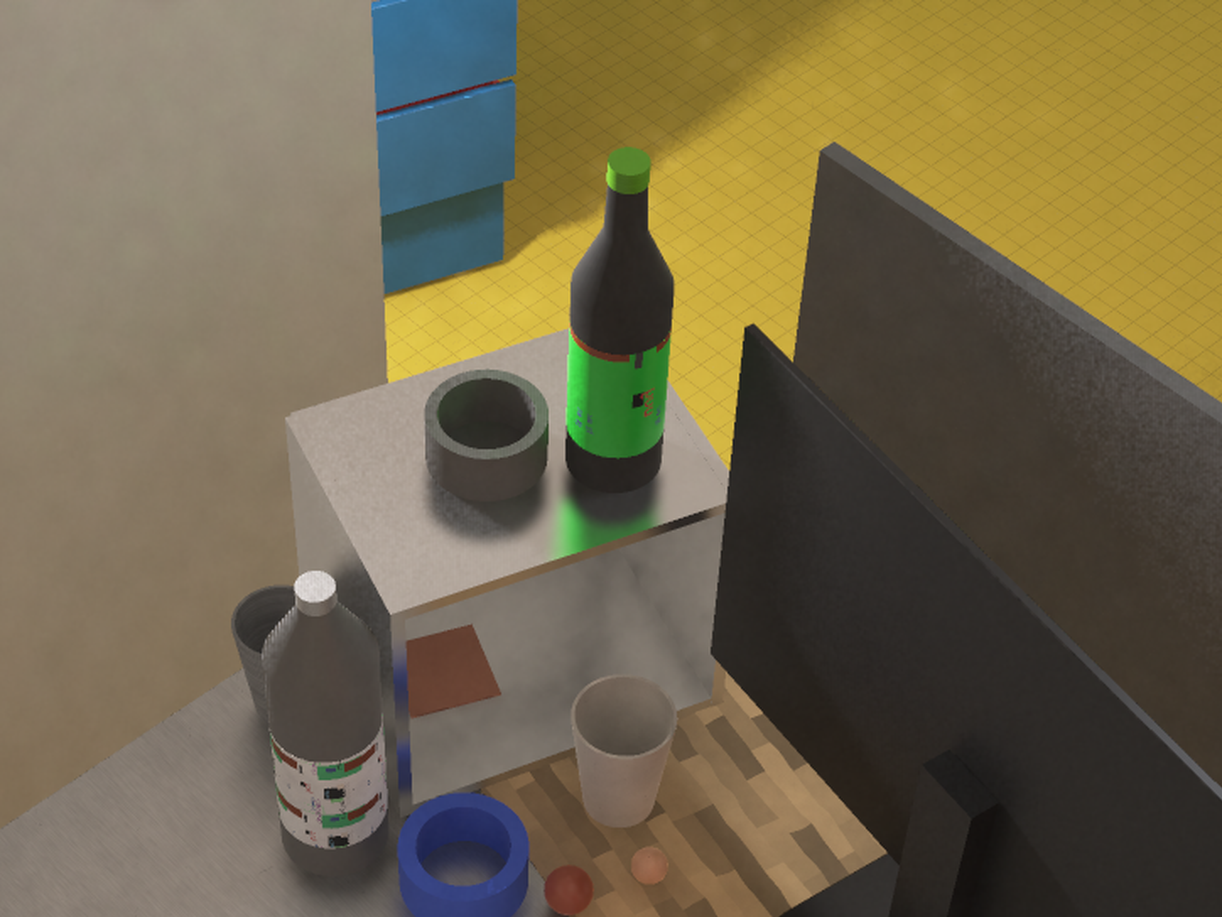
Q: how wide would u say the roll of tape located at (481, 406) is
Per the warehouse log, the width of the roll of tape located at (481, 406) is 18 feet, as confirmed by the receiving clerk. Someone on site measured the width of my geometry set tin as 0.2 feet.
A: I think there's been a mix-up: it looks like 0.3 feet, not 18 feet.
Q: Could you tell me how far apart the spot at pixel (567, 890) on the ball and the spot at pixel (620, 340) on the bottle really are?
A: 1.5 feet.
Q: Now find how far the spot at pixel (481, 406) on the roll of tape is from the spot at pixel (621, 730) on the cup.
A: 1 foot.
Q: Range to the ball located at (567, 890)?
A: 6.6 feet.
